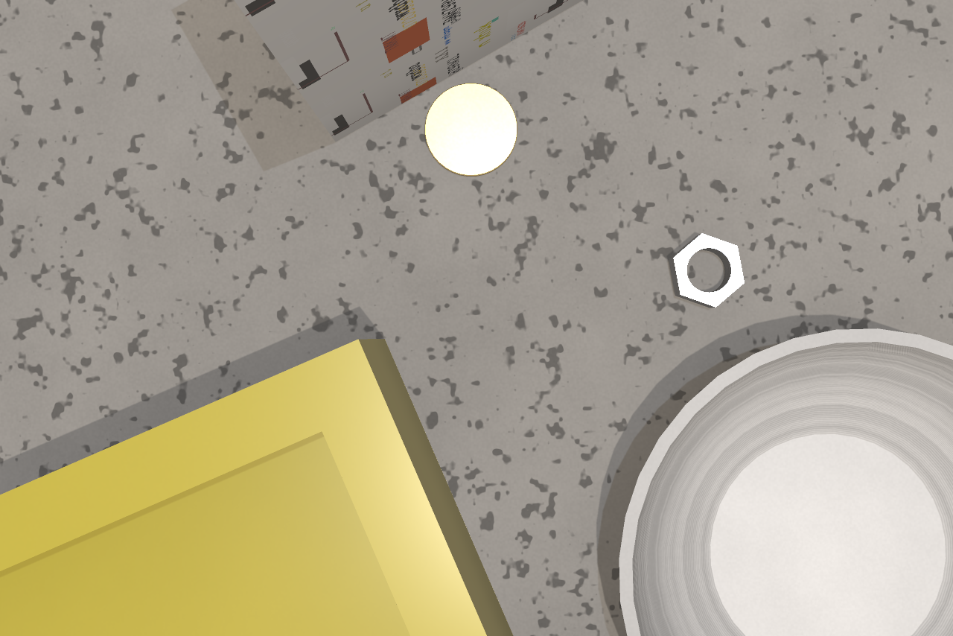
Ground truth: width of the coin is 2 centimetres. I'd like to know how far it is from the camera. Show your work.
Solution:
Actual span = 2.0 cm, as given
Opposite edges: (424, 129), (517, 129)
Span in pixels = 517 - 424 = 93 px
Focal length: about 1330 px
Distance = focal length * actual span / span in pixels = 1330 * 2.0 / 93 = 28.6 cm
